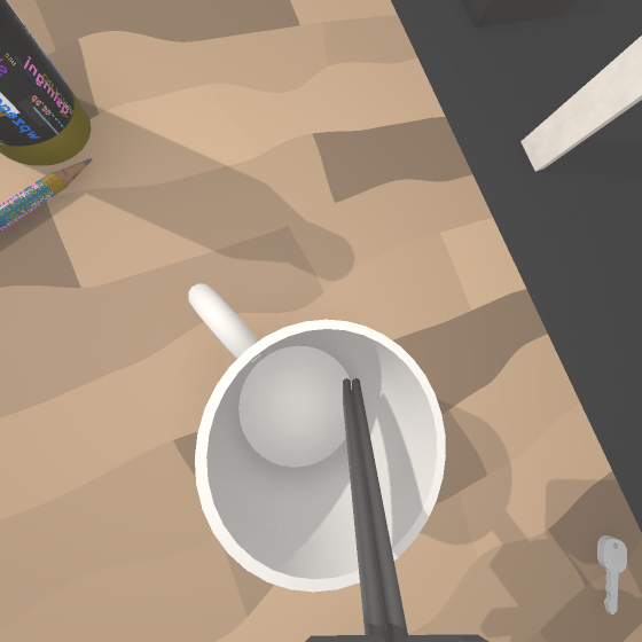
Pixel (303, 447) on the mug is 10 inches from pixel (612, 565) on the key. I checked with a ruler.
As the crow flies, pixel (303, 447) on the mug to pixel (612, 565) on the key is 10 inches.
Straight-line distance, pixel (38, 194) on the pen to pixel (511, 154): 78 inches.
